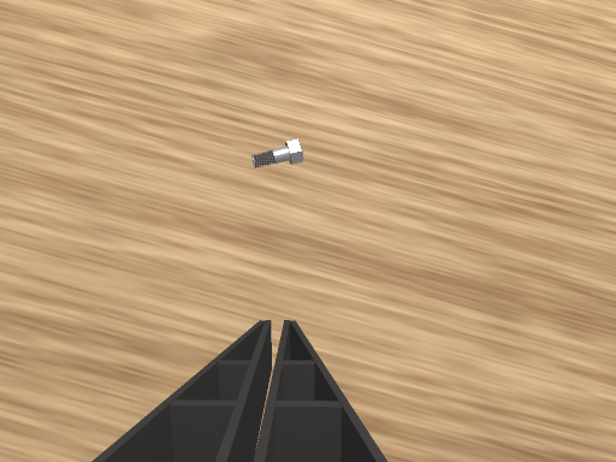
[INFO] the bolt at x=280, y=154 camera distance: 19 cm
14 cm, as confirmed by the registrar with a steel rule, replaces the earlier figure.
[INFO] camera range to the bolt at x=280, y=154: 14 cm
